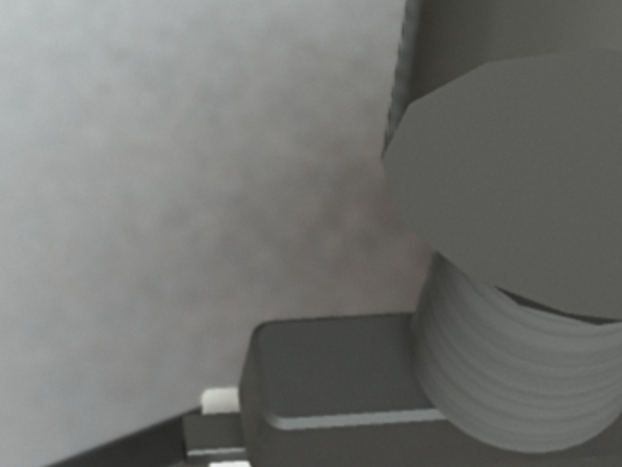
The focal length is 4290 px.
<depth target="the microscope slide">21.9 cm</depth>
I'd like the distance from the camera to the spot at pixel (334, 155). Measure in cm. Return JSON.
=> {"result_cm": 186.1}
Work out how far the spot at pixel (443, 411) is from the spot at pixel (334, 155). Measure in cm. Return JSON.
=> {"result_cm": 100.3}
